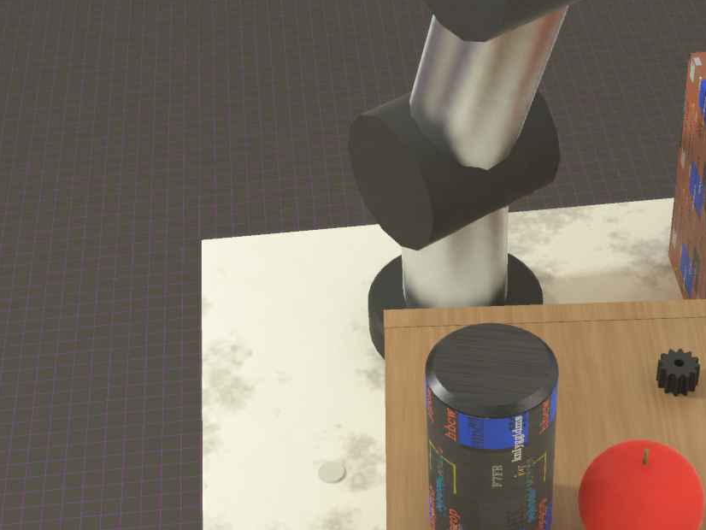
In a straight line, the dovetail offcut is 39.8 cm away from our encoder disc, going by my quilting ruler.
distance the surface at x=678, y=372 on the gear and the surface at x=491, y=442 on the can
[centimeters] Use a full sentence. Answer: A string stretched from the surface at x=678, y=372 on the gear to the surface at x=491, y=442 on the can would measure 19.2 cm.
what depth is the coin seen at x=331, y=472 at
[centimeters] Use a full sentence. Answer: The range from the camera to the coin seen at x=331, y=472 is 113.3 cm.
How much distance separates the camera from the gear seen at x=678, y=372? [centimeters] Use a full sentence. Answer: The distance from the camera to the gear seen at x=678, y=372 is 91.1 cm.
